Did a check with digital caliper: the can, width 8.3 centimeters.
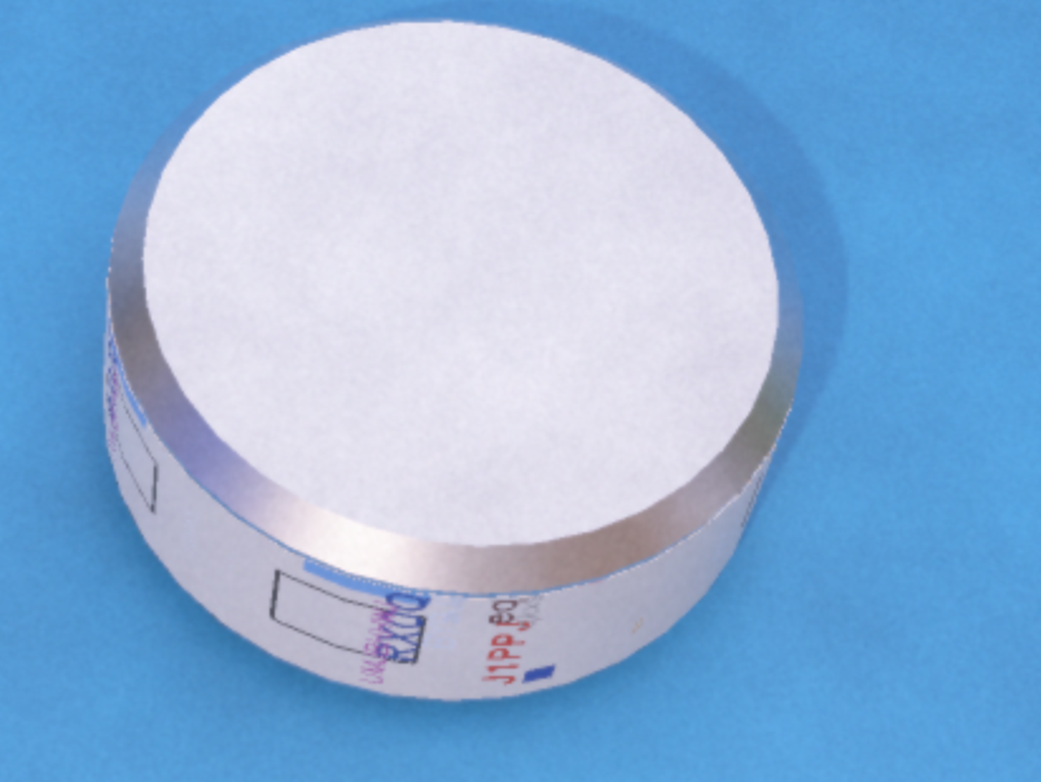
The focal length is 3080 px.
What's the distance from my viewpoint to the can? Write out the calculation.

Real size = 8.3 cm (as stated)
Endpoints: (114, 233), (761, 481)
Size in pixels = √((761 − 114)² + (481 − 233)²) = 693 px
Distance from the camera = focal length × real size / size in pixels = 3080 × 8.3 / 693 = 36.9 cm
